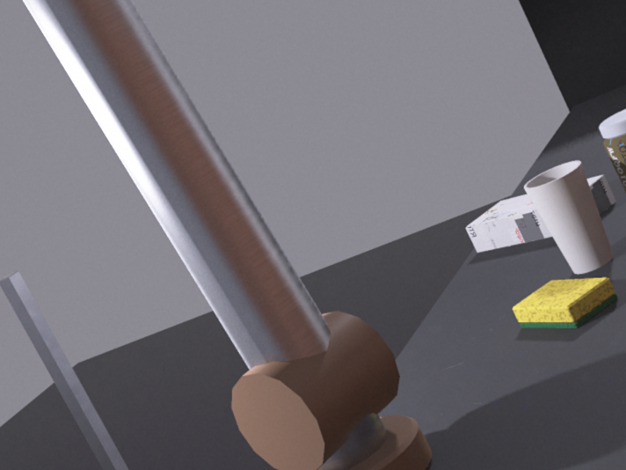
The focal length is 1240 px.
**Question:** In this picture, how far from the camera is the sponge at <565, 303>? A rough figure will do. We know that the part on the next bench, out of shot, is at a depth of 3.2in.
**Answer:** Approx. 48in

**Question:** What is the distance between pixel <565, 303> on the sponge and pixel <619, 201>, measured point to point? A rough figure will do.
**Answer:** Approx. 16in

